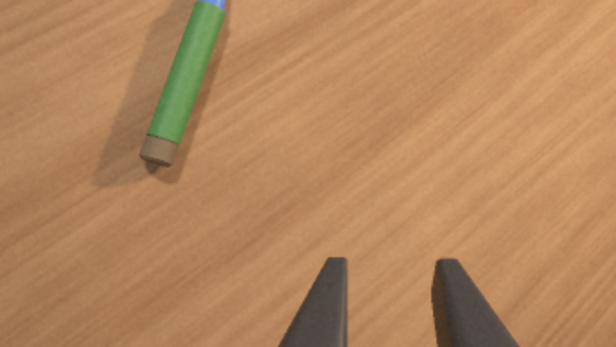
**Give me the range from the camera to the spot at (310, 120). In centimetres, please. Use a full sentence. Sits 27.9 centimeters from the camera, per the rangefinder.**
Along the camera's viewing axis, the spot at (310, 120) is 27.9 centimeters out.

